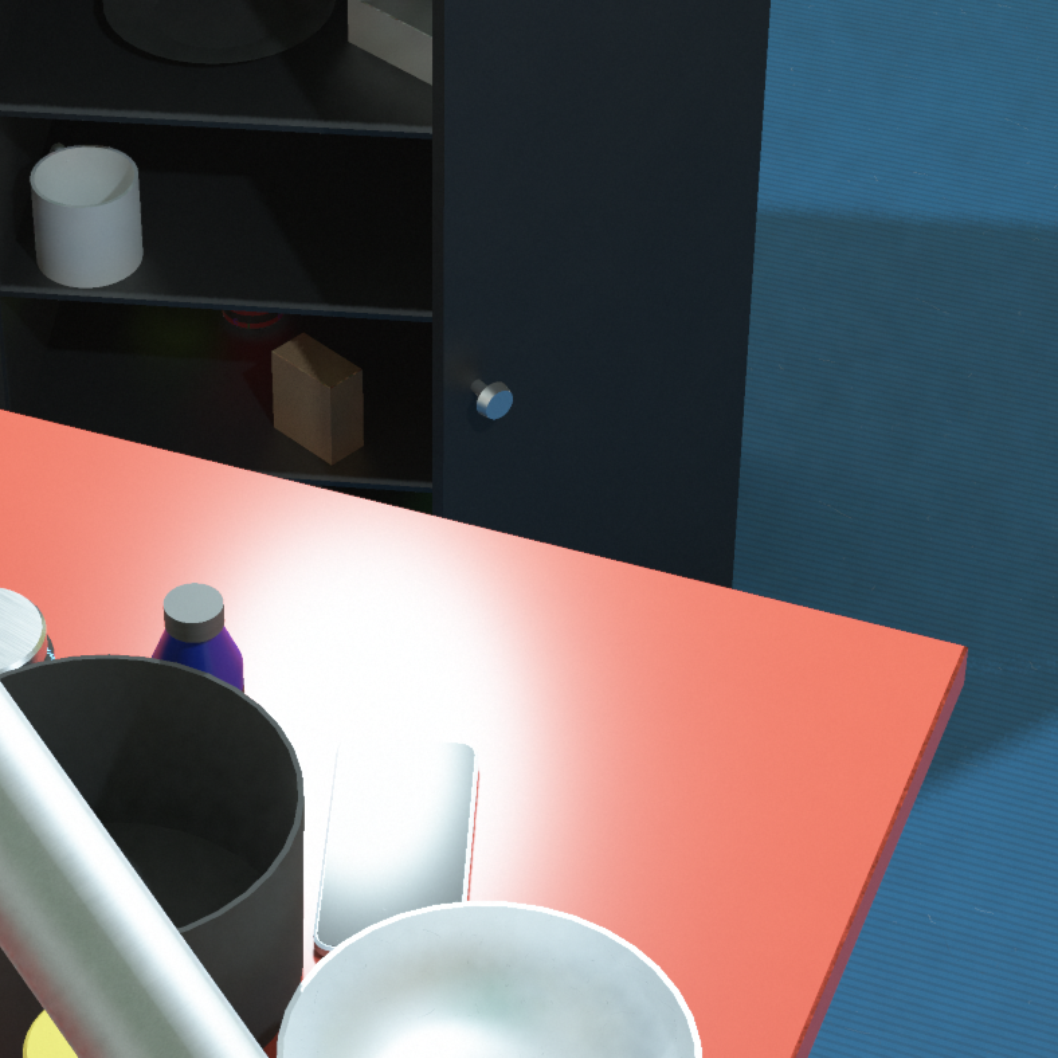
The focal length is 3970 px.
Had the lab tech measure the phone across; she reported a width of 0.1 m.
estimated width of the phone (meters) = 0.1
